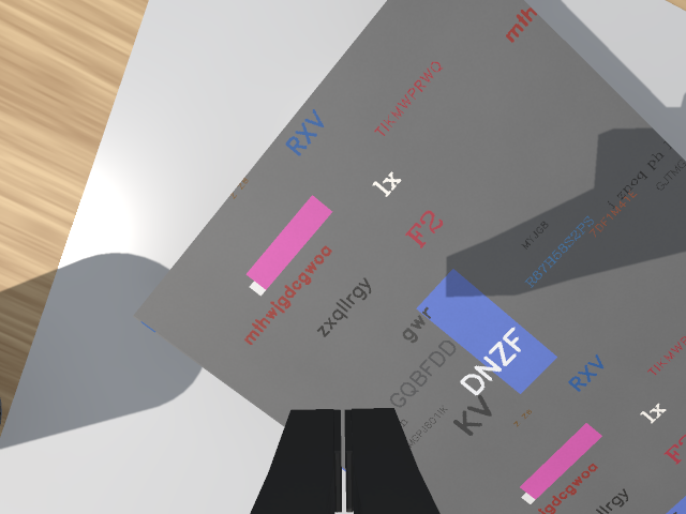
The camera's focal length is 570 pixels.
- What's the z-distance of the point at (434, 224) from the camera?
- roughly 17.3 cm
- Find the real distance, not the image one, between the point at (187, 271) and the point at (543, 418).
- roughly 12.6 cm
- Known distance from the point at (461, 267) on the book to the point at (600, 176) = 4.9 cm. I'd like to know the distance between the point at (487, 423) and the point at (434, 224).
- roughly 7 cm
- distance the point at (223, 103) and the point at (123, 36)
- roughly 3.6 cm
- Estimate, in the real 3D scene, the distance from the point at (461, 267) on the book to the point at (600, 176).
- 4.9 cm
